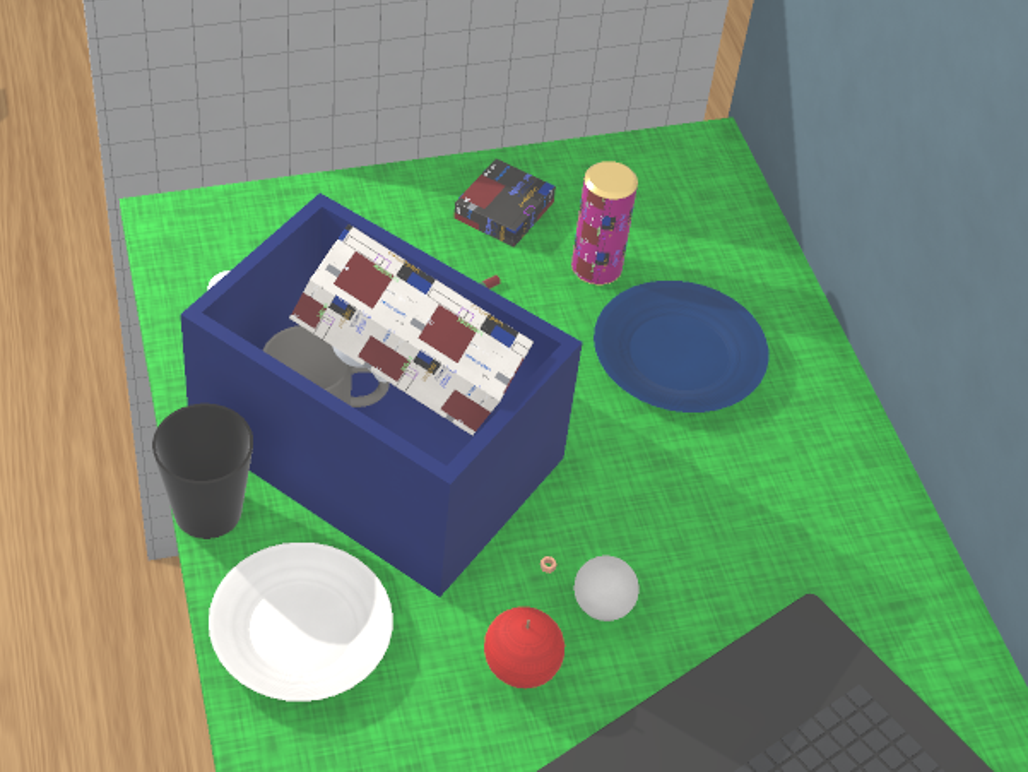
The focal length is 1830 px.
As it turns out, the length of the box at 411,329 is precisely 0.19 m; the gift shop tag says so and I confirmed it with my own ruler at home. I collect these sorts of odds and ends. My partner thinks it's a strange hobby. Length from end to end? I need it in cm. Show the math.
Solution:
True size ≈ 19.0 cm (given)
No estimate is needed, so the answer is 19.0 cm.
